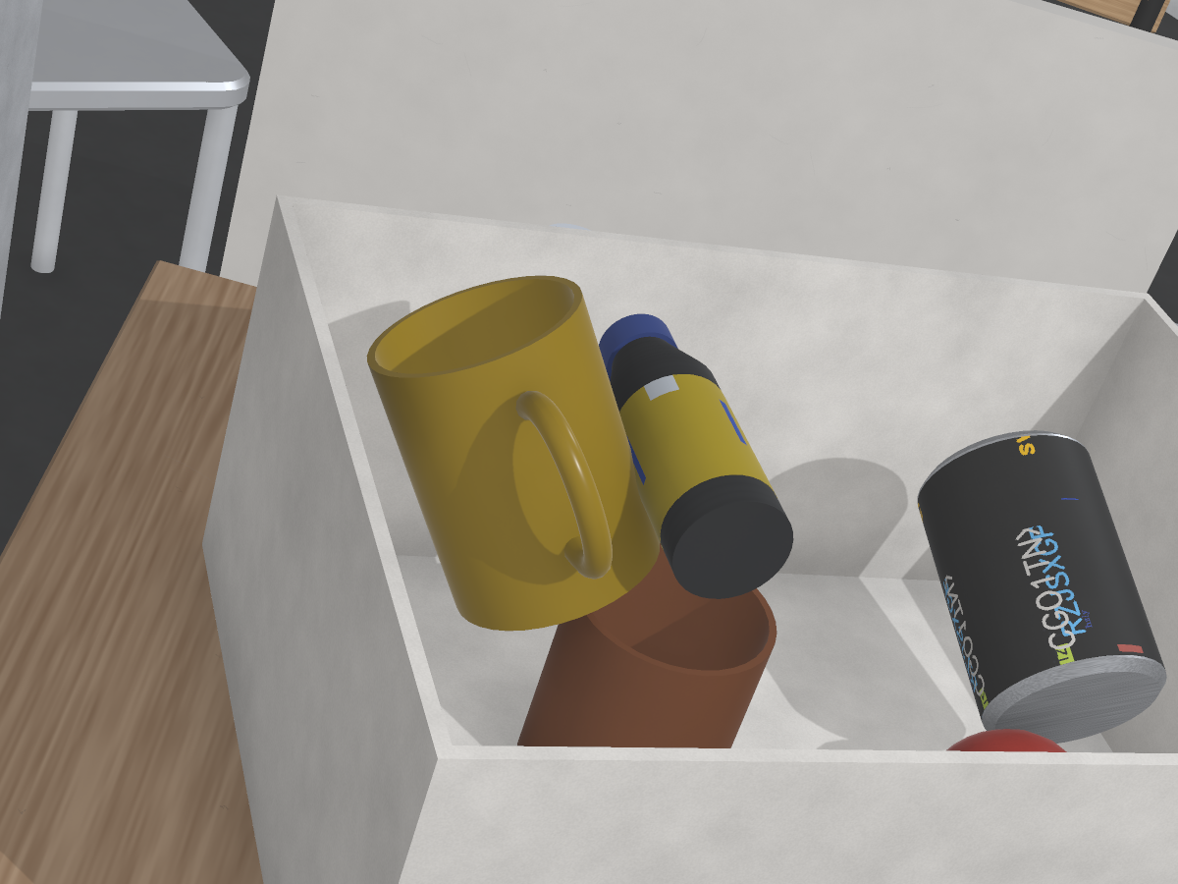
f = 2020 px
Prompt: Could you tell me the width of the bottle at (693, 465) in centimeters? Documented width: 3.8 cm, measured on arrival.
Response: 3.8 cm

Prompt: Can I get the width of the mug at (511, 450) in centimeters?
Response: approximately 7 cm

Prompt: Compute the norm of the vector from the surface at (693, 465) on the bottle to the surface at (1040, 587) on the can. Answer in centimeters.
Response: approximately 14.6 cm

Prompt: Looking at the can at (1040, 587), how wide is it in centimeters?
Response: approximately 6.4 cm

